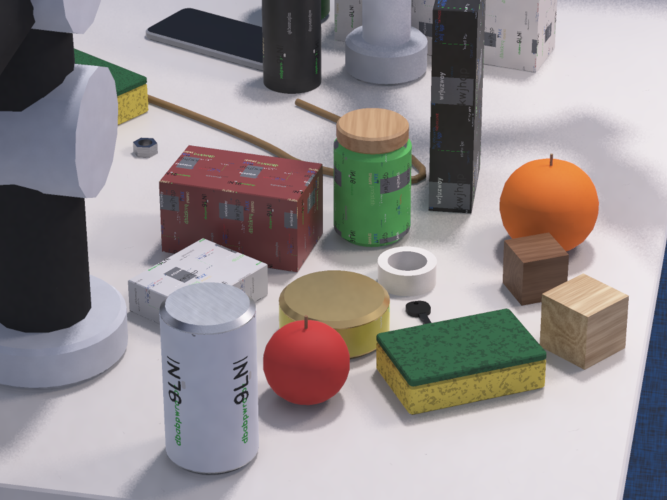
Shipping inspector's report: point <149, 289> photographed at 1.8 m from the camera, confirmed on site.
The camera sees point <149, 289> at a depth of 1.8 m.
